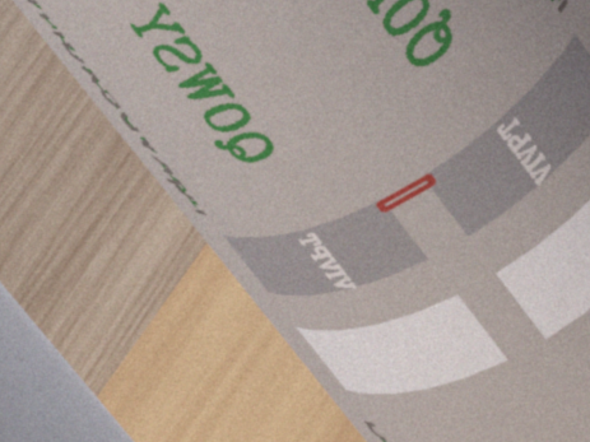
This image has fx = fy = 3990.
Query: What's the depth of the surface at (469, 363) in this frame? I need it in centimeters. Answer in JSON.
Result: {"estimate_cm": 49.2}
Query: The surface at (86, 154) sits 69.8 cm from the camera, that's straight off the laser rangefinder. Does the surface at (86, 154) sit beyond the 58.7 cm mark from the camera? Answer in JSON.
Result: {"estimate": true}
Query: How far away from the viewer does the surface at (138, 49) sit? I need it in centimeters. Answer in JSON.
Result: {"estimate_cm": 47.1}
